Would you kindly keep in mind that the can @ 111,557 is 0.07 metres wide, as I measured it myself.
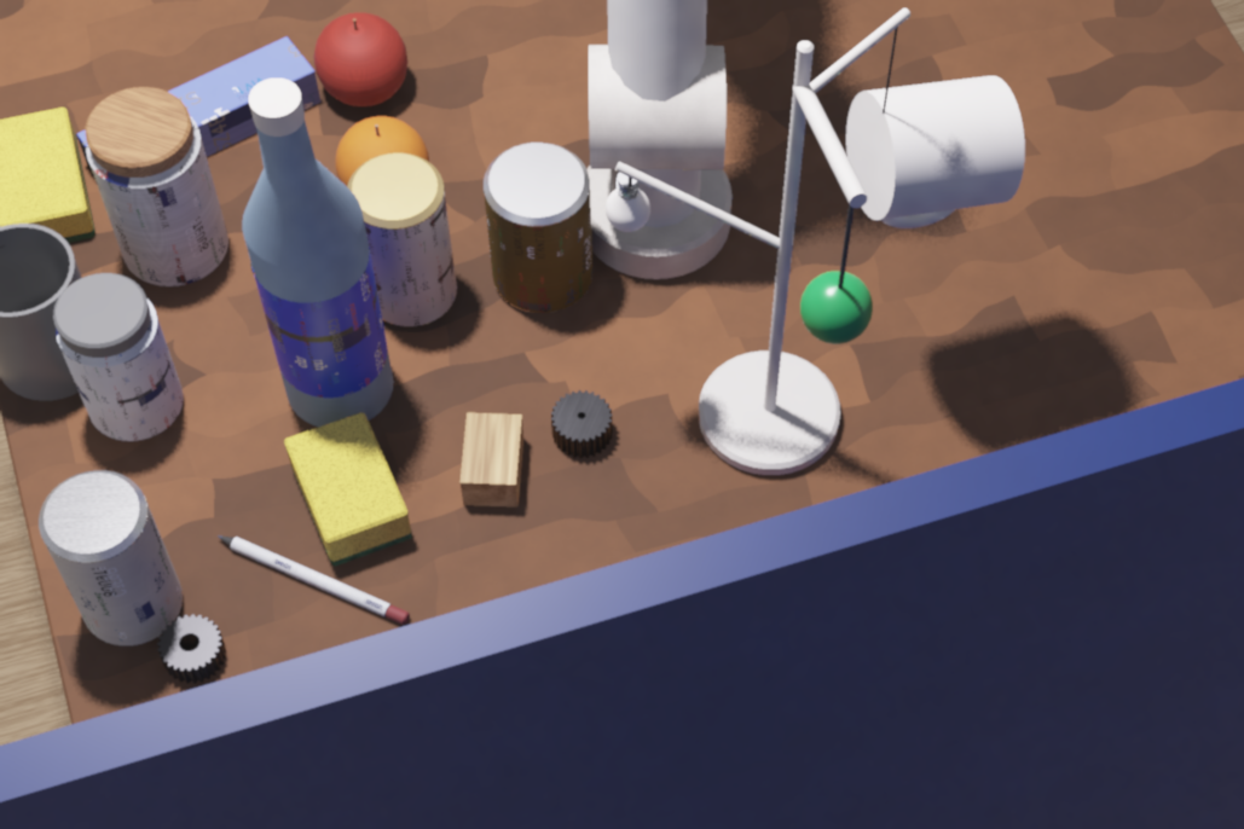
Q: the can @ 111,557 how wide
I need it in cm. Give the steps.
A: True size ≈ 7.0 cm, as given
Answer: 7.0 cm
